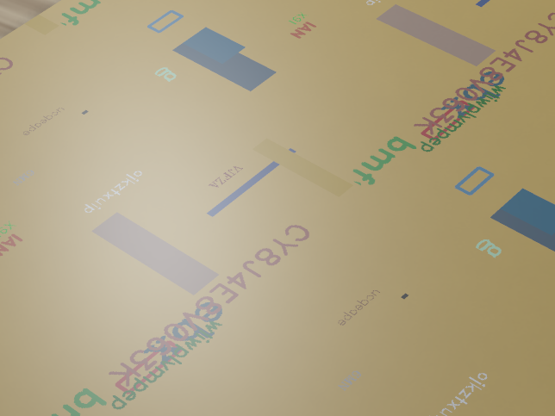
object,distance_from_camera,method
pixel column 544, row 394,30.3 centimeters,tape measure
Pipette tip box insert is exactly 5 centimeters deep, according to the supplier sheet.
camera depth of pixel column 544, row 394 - 30.3 centimeters
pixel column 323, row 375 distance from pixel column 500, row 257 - 4.6 centimeters
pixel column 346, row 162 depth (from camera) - 35.4 centimeters
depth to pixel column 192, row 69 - 38.1 centimeters
